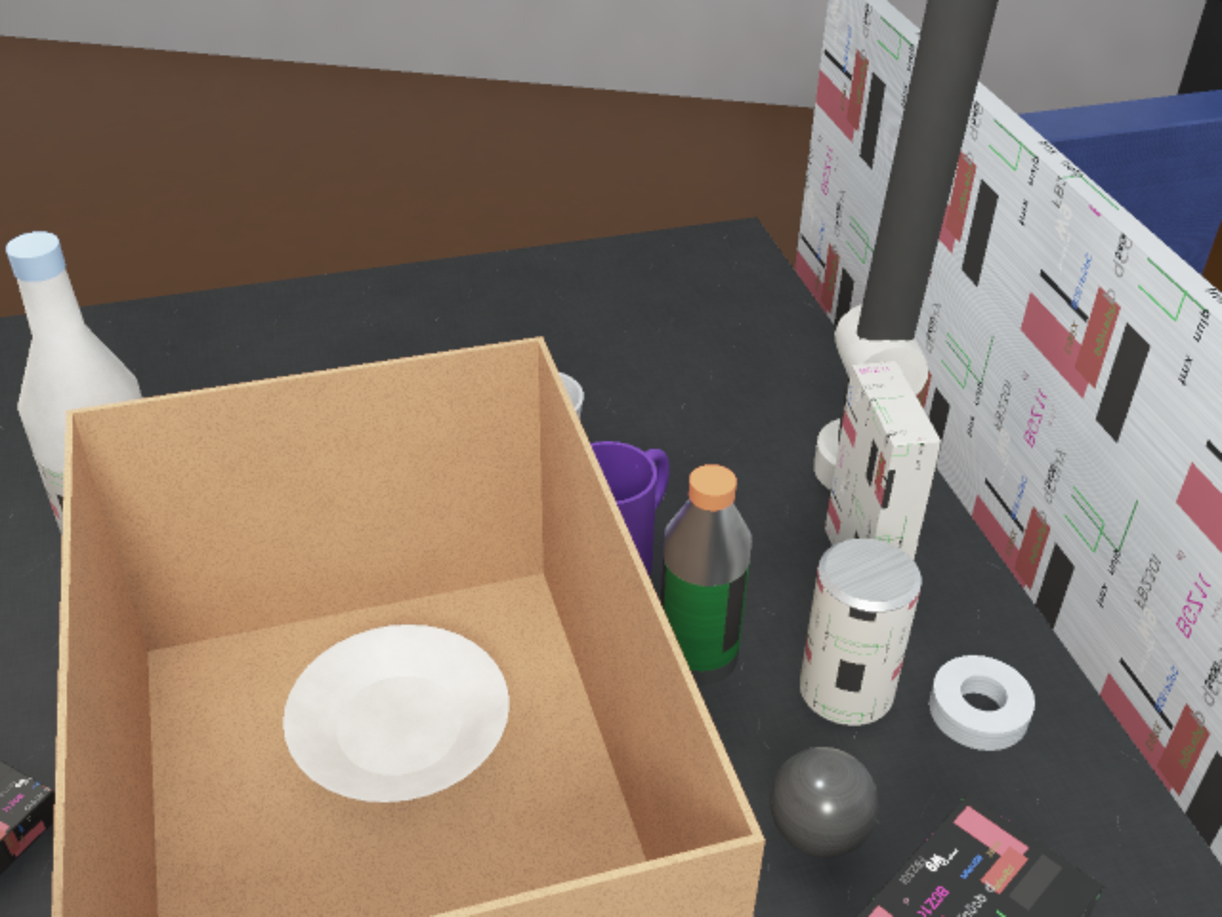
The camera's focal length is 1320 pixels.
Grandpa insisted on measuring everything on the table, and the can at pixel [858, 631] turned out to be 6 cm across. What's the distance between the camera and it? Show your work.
Physical size: about 6.0 cm, as given
Endpoints: (809, 622), (905, 641)
Size in pixels = sqrt((905 - 809)^2 + (641 - 622)^2) = 98 px
Distance = focal length * physical size / size in pixels = 1320 * 6.0 / 98 = 80.8 cm
